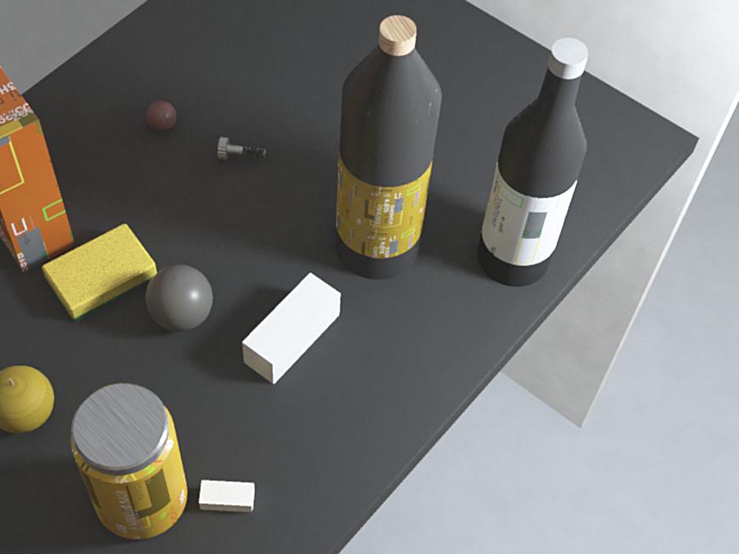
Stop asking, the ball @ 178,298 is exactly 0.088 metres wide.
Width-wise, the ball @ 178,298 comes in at 0.088 metres.
